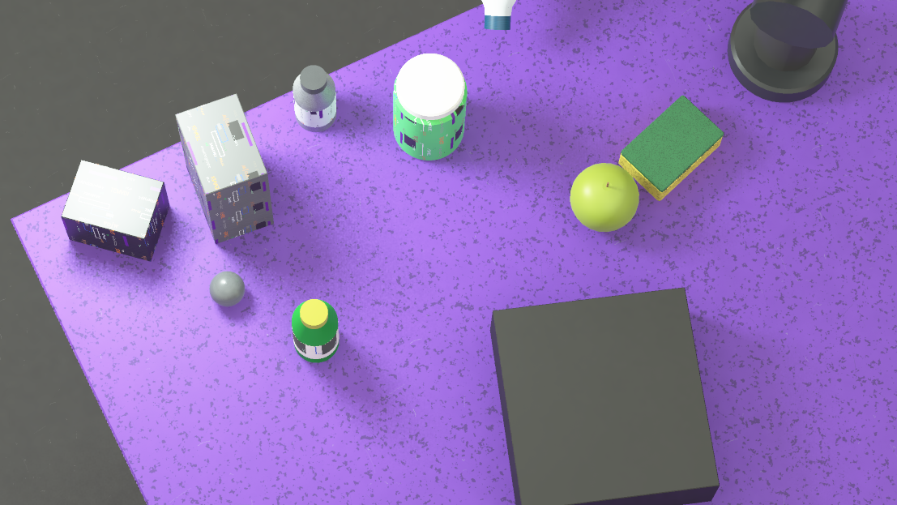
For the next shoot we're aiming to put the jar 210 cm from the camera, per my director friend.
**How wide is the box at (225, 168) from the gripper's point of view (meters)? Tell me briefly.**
0.08 metres or so.

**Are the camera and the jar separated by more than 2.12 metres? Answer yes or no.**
yes

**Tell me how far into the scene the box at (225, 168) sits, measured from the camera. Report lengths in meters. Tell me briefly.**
Looks like 2.61 metres.

